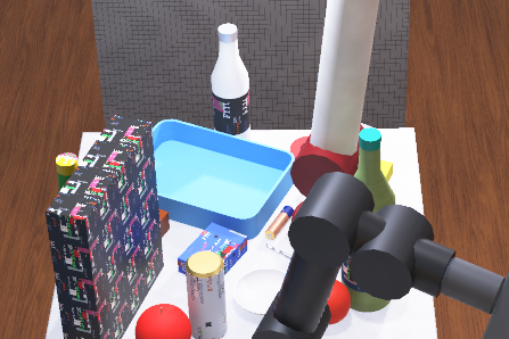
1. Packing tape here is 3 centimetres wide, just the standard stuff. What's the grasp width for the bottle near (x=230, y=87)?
6 centimetres
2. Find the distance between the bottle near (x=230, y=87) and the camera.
237 centimetres
